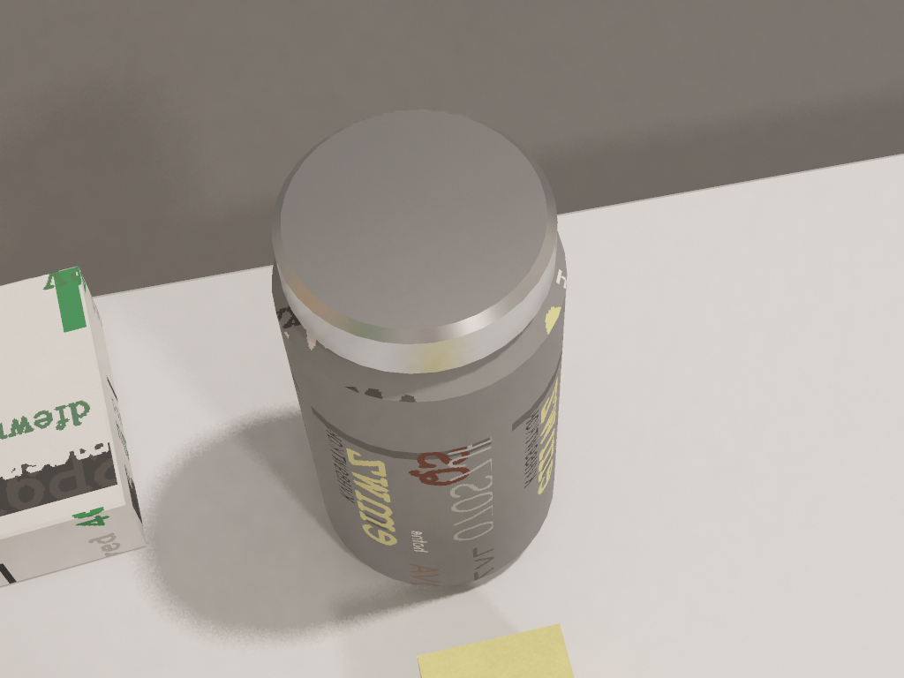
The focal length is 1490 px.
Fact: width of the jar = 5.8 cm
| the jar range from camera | 28 cm |
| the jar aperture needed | 5.8 cm |
